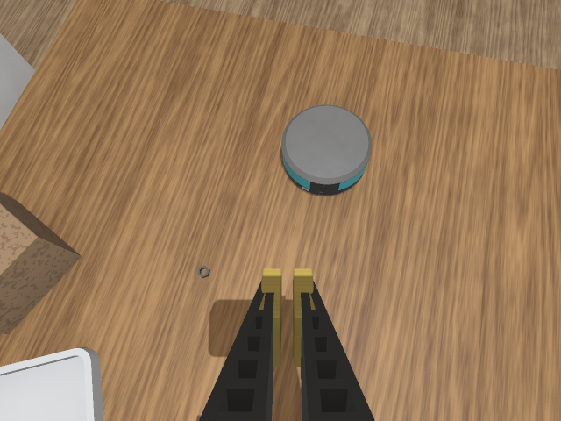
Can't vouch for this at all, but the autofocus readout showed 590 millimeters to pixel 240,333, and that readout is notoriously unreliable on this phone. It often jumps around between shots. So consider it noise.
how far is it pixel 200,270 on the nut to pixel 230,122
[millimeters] 161 millimeters.
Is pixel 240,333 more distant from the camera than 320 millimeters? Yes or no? No.
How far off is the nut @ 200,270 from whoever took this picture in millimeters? 352 millimeters.
